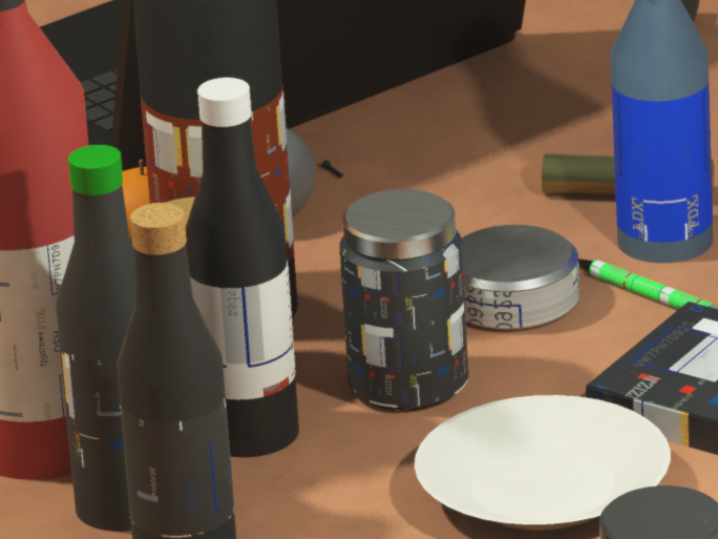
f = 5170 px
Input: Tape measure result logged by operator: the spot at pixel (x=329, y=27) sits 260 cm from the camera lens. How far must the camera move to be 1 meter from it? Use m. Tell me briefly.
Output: That comes to 1.6 meters.
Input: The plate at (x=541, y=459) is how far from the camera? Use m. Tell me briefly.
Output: It's 2.31 meters away.
